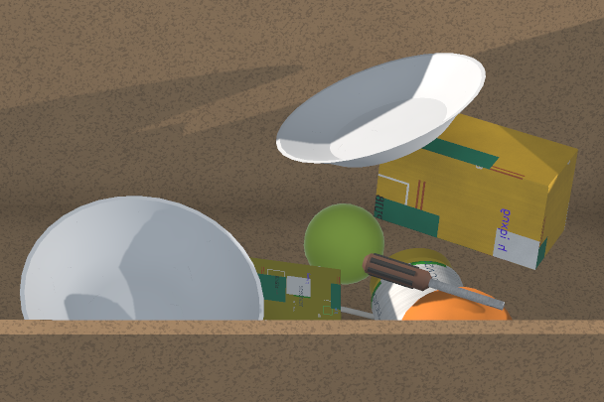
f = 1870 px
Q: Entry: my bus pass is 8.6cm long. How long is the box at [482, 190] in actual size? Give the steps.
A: Depth ~ 137.2 cm
Edges: (394, 159), (566, 212)
Apparent size = sqrt((566 - 394)**2 + (212 - 159)**2) = 180 px
Real size = depth * apparent size / focal length = 137.2 * 180 / 1870 = 13.2 cm
